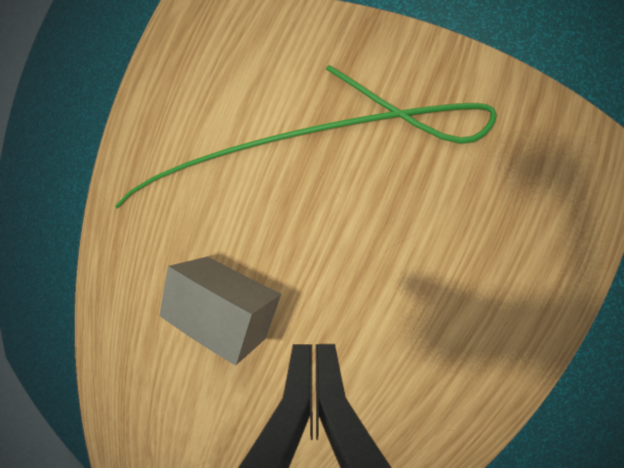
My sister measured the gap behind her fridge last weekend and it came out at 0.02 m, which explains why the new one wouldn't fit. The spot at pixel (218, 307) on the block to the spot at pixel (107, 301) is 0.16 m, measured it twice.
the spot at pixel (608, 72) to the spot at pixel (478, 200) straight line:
1.142 m
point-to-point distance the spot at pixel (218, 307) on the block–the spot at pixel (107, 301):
0.16 m
